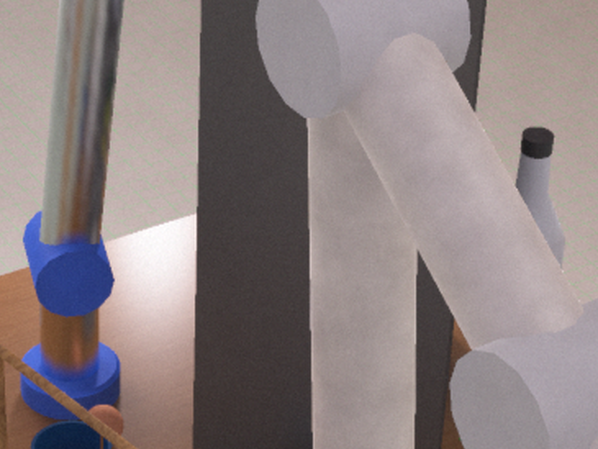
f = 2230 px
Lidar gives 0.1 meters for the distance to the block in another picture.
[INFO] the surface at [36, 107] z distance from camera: 4.3 meters.
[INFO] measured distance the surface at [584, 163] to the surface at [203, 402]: 2.2 meters.
